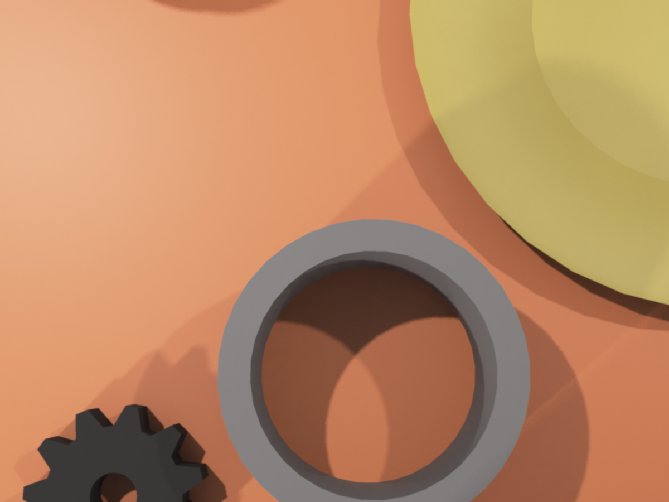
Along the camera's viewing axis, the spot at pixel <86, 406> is 34.7 cm out.
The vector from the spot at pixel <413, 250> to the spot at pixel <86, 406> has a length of 13.2 cm.
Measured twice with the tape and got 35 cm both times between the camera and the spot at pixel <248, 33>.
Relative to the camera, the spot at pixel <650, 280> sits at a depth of 32.4 cm.
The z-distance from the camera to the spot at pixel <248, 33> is 35 cm.
